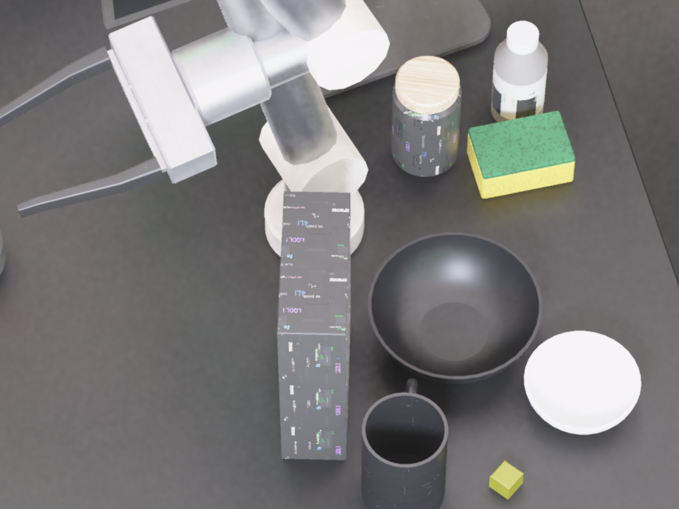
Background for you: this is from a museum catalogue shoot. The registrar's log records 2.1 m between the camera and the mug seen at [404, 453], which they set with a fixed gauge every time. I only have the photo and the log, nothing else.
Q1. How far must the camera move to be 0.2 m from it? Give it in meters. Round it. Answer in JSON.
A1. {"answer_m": 1.9}

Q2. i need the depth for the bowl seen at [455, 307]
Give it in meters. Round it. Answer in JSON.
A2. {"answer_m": 2.2}

